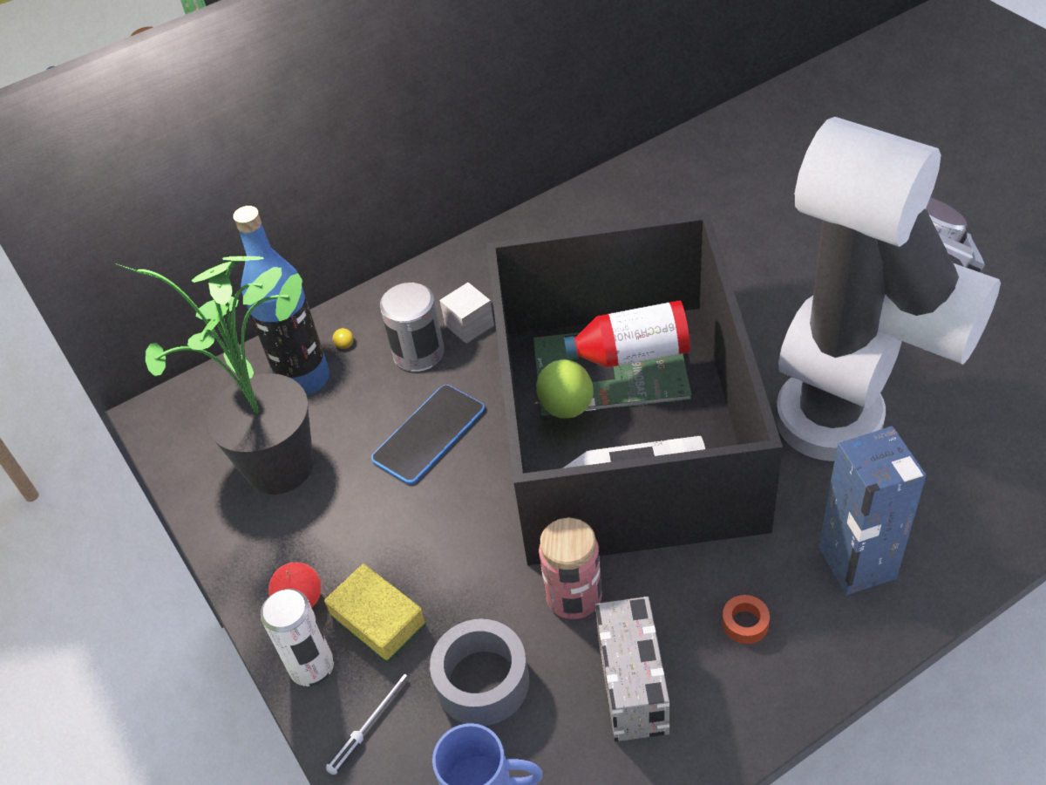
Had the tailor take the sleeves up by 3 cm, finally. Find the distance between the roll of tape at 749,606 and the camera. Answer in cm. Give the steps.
Actual size ≈ 5.2 cm
Edges: (723, 619), (769, 619)
Size in the image = 769 - 723 = 46 px
Focal length ≈ 1160 px
Distance = focal length × actual size / size in the image = 1160 × 5.2 / 46 = 131.1 cm
